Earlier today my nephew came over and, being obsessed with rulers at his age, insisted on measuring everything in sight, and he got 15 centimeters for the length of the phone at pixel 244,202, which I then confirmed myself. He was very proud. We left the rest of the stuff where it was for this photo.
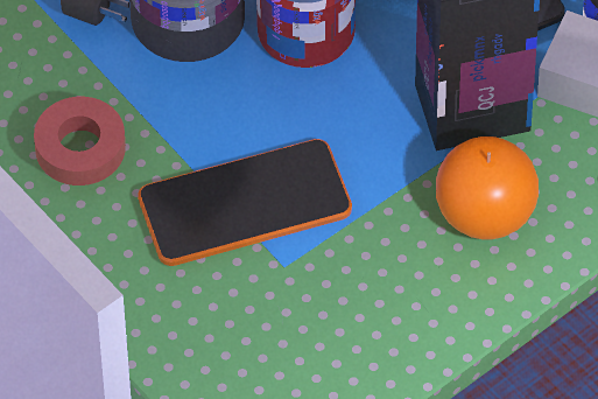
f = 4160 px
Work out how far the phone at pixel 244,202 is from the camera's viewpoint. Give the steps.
Physical span ≈ 15.0 cm (as stated)
Endpoints: (148, 228), (341, 175)
Span in the image = √((341 − 148)² + (228 − 175)²) = 200 px
Distance = focal length × physical span ÷ span in the image = 4160 × 15.0 ÷ 200 = 312.0 cm
